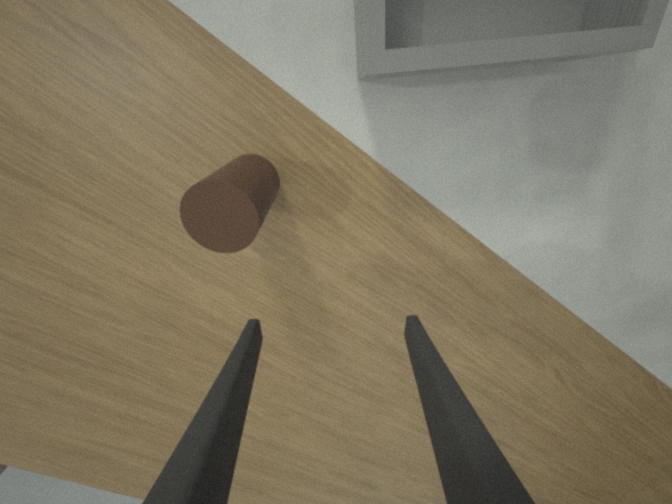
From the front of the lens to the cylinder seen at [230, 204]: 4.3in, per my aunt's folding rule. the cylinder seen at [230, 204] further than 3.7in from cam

Yes.

